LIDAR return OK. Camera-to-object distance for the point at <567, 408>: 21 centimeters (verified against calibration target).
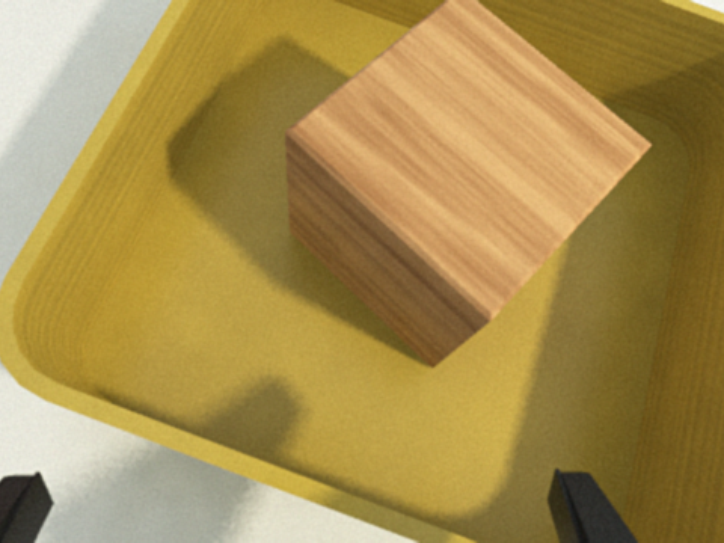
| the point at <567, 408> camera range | 21 centimeters |
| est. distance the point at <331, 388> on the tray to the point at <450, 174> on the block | 8.8 centimeters |
